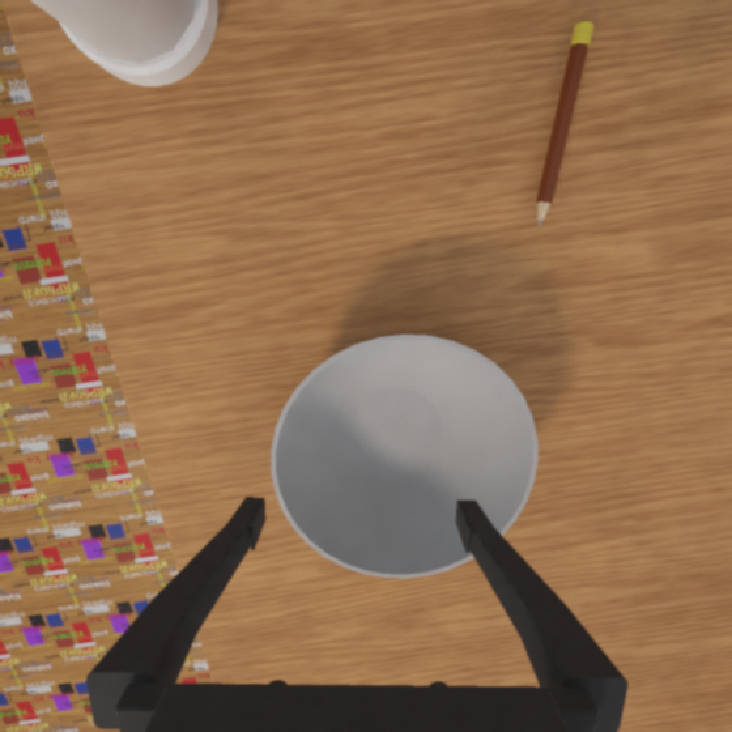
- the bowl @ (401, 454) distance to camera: 13.1 inches
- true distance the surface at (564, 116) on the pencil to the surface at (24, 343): 48.3 inches
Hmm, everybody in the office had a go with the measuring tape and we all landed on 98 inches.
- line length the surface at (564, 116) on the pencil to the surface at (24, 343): 98 inches
